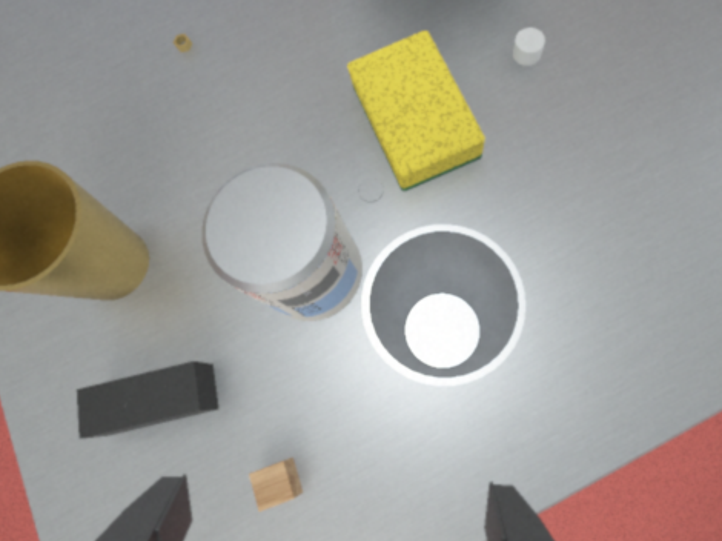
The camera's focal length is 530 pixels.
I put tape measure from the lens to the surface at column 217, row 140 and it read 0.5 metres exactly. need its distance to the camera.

0.5 metres.

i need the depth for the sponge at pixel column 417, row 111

About 0.437 metres.

